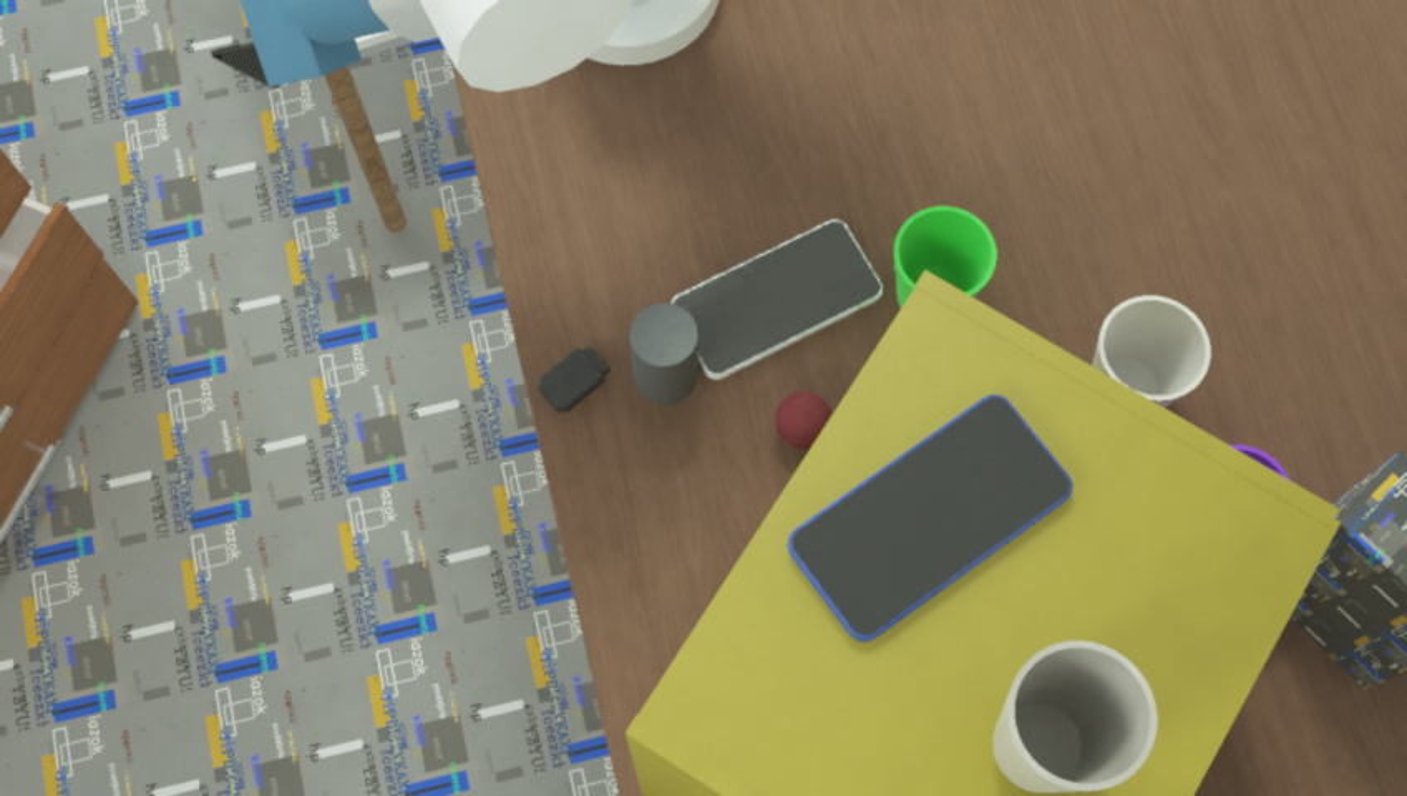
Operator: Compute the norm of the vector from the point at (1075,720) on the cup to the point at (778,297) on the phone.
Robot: 45.9 cm
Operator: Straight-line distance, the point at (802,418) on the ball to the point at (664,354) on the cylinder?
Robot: Straight line: 10.5 cm.
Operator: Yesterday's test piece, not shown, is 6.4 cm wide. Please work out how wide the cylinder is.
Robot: I'd say 4.2 cm.
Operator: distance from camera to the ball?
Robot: Depth: 118 cm.
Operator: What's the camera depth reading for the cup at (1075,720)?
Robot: About 86.4 cm from the camera.
